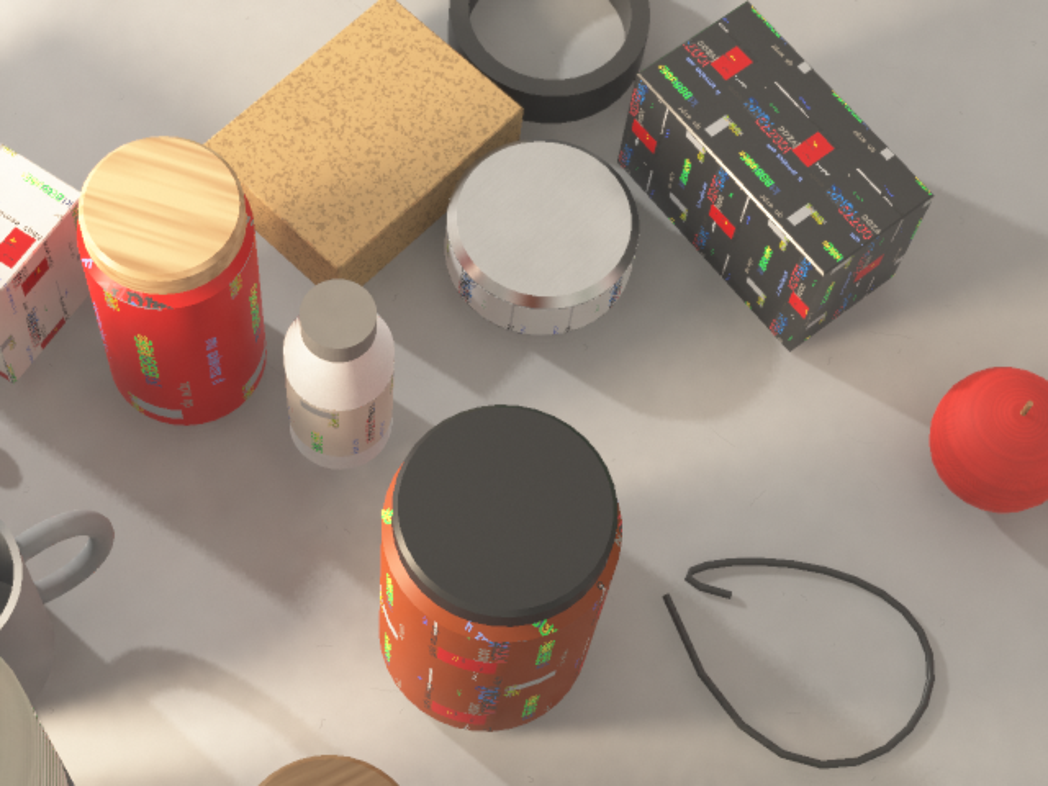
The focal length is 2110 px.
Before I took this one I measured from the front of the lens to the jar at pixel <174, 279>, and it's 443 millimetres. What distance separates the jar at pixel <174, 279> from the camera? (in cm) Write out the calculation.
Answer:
Depth ≈ 44.3 cm (your figure)
Answer: 44.3 cm
